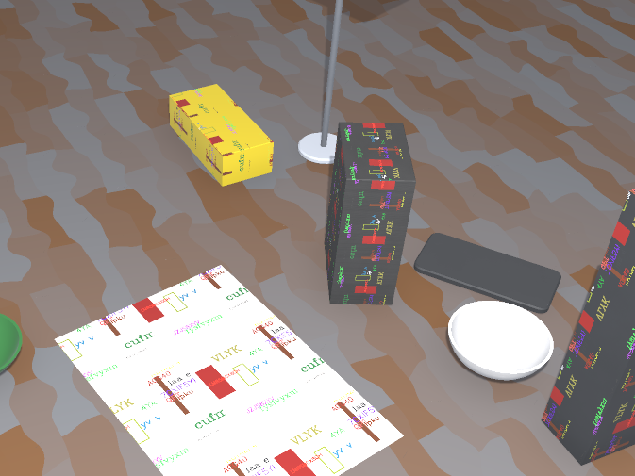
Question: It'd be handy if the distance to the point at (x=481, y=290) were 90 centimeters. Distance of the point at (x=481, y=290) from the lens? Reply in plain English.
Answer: The point at (x=481, y=290) is at a depth of 104.5 centimeters.

